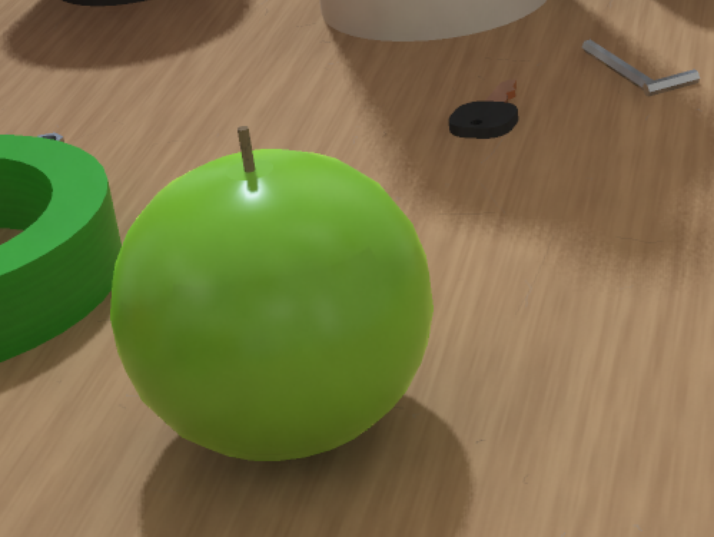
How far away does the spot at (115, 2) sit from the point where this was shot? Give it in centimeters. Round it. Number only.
73
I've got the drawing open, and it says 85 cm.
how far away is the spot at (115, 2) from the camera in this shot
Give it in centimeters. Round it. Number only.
85
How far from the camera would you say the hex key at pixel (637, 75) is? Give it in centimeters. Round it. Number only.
69
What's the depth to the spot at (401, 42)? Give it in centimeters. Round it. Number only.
76
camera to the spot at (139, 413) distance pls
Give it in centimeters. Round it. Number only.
53
